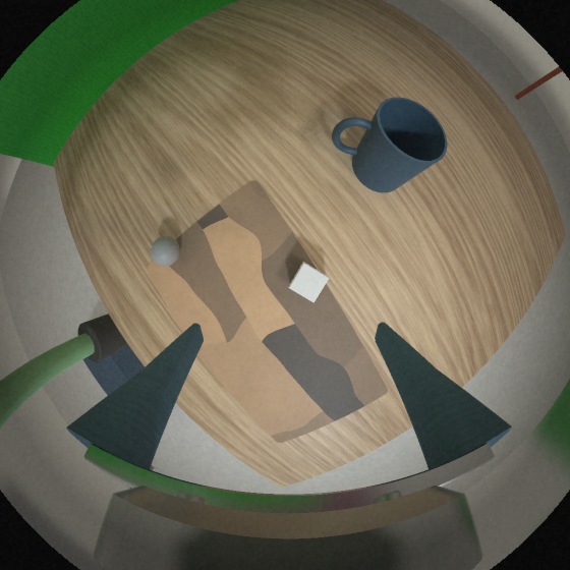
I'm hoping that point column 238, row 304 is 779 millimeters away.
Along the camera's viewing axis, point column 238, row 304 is 297 millimeters out.
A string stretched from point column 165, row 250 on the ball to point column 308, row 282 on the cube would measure 189 millimeters.
